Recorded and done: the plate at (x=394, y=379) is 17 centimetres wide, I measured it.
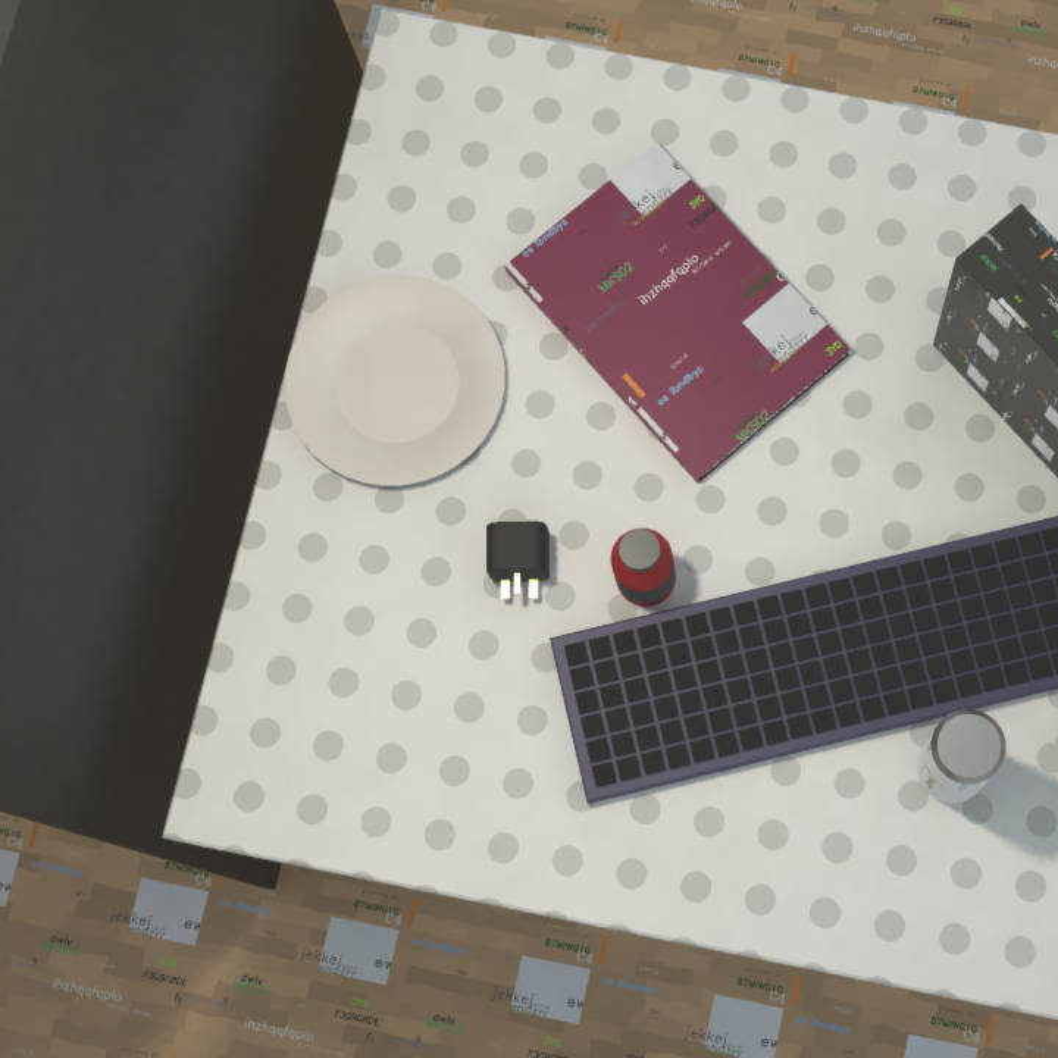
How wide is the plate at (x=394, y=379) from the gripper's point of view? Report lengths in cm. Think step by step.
Real size = 17.0 cm (your figure)
There's nothing to calculate: the width is 17.0 cm.
